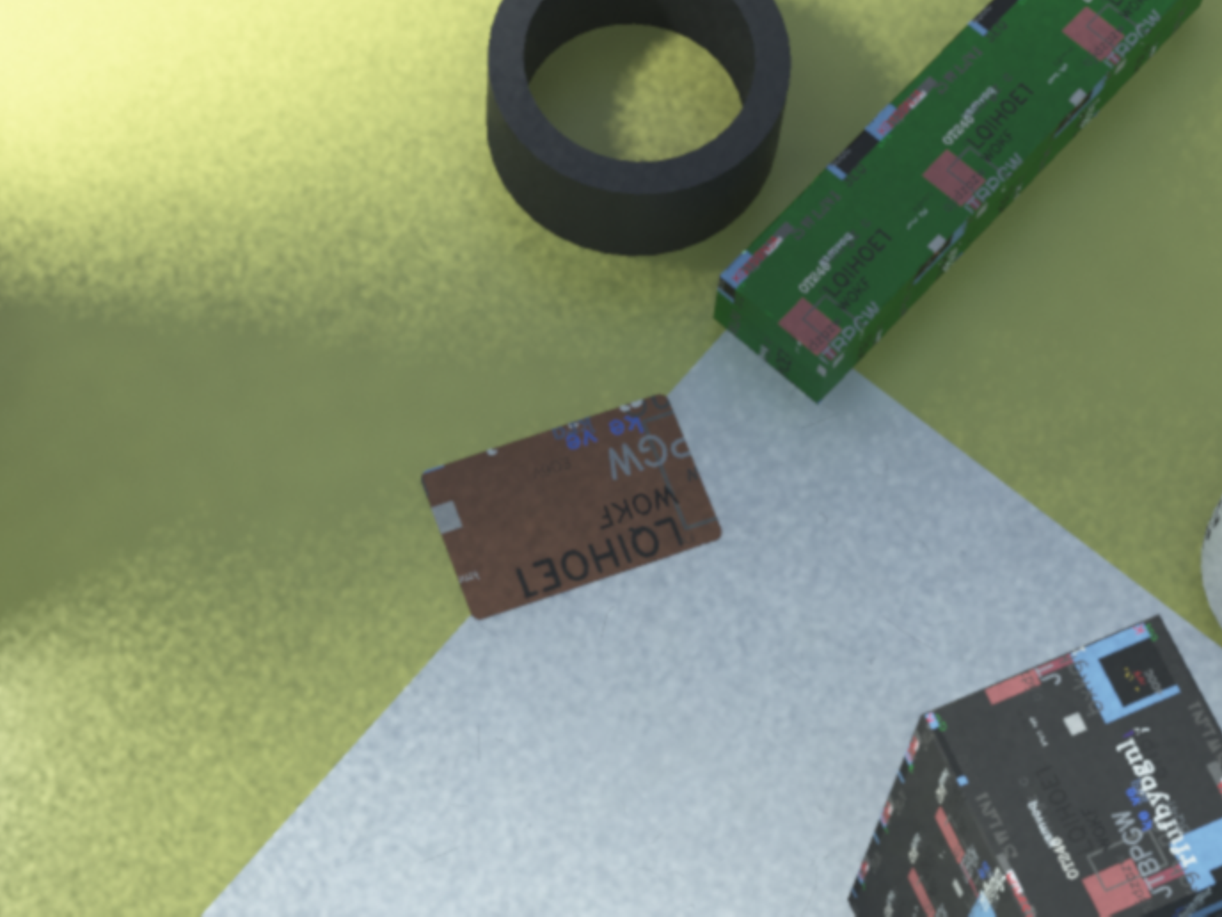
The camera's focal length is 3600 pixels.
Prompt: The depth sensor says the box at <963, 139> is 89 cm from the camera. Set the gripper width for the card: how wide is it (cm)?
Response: 4 centimetres

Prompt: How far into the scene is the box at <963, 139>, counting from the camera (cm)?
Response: 89 centimetres

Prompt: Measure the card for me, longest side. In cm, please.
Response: 6.4 centimetres

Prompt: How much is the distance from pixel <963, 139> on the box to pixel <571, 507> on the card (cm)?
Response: 13.3 centimetres

